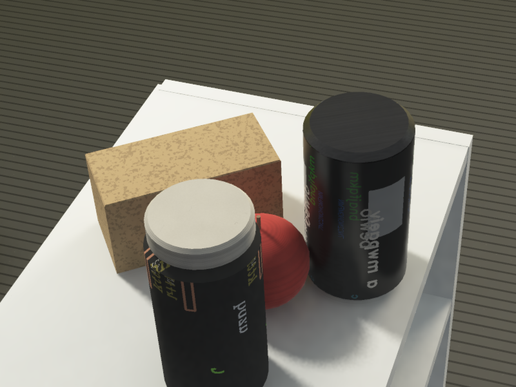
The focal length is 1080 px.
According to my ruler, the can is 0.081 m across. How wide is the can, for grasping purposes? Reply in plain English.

0.081 m

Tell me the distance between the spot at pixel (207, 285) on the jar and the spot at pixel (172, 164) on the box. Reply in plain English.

I get 0.211 m.

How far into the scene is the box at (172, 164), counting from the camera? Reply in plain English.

0.887 m.

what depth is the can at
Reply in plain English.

That's 0.788 m.

